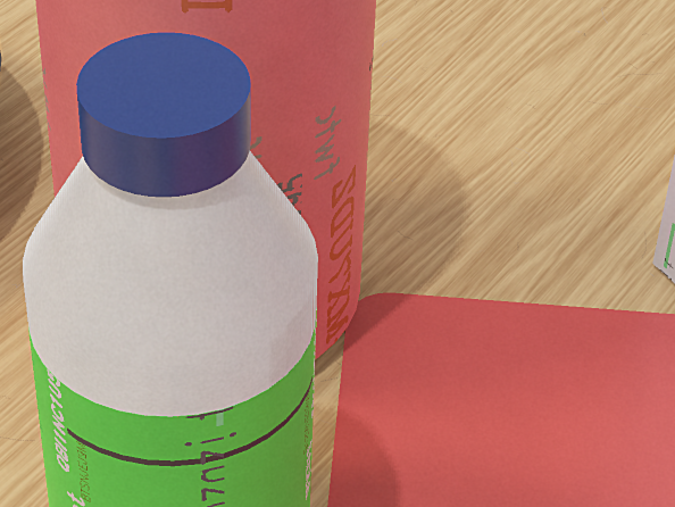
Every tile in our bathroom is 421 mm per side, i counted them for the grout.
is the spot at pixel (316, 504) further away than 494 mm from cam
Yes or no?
No

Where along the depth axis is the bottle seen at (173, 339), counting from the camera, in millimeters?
Maybe 320 mm.

